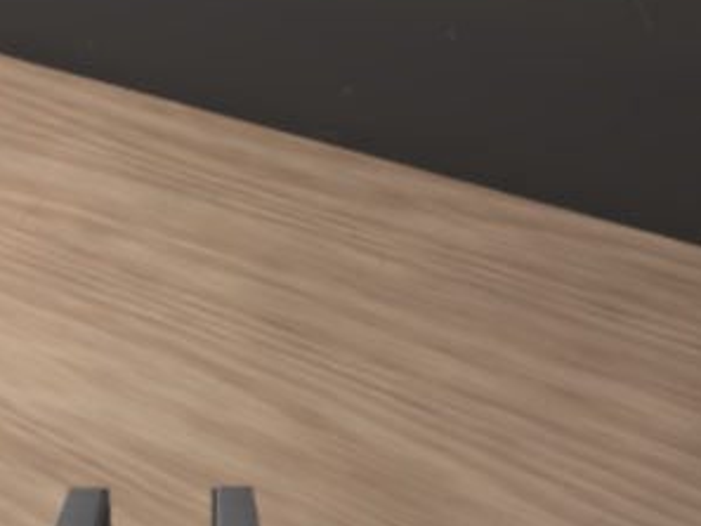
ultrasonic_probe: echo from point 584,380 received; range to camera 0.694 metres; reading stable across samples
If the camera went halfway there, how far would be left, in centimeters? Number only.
34.7
